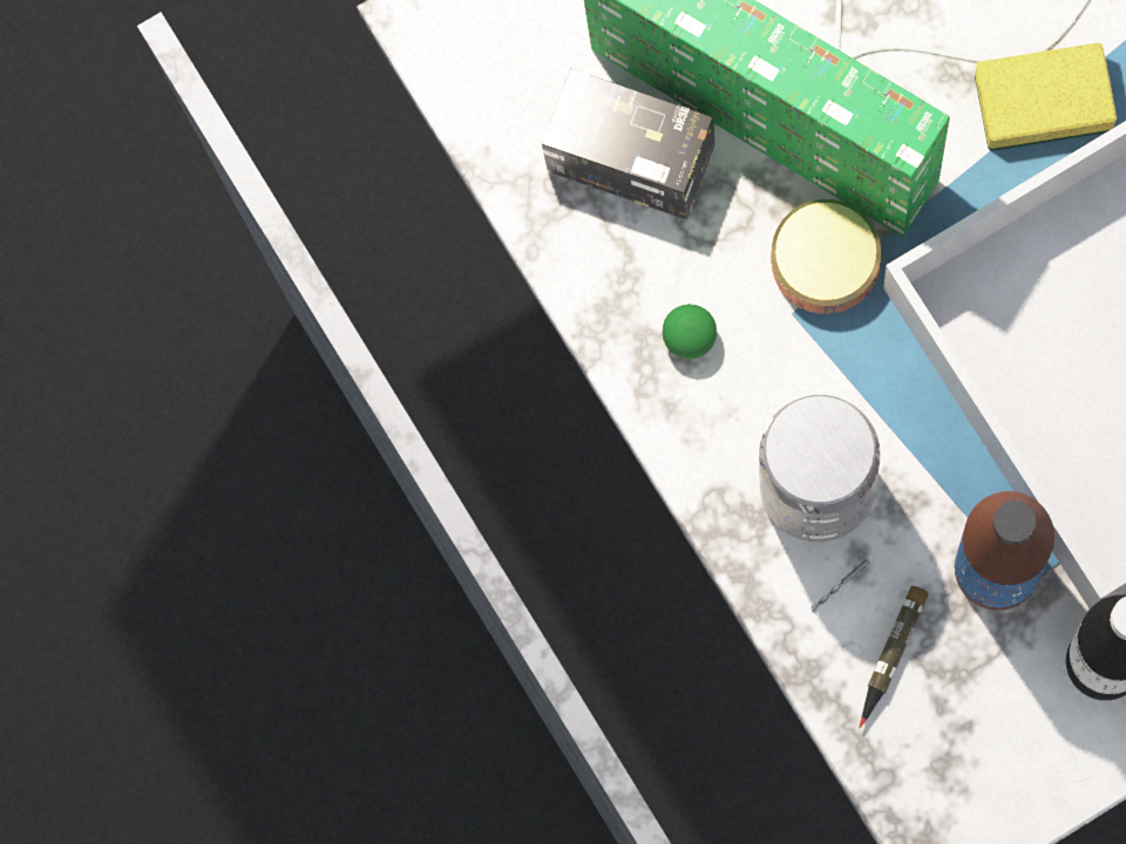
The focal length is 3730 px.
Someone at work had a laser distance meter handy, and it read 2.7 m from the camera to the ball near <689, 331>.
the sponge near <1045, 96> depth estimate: 2.7 m.
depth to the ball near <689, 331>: 2.7 m.
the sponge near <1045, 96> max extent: 0.1 m.
